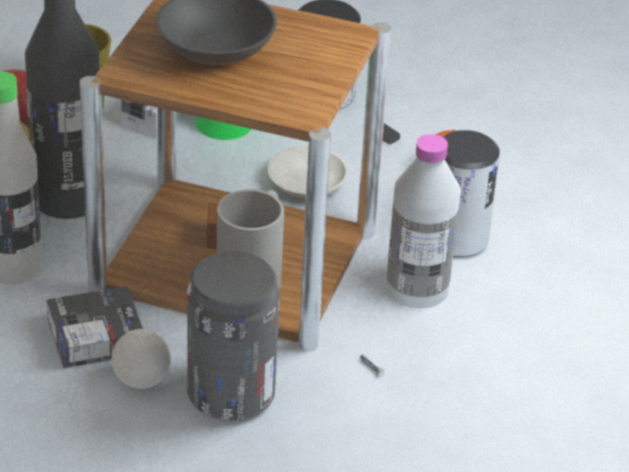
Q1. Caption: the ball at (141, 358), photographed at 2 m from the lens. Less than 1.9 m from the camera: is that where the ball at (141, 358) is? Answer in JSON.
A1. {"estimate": false}

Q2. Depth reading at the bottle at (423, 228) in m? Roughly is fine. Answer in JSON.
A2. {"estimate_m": 2.1}

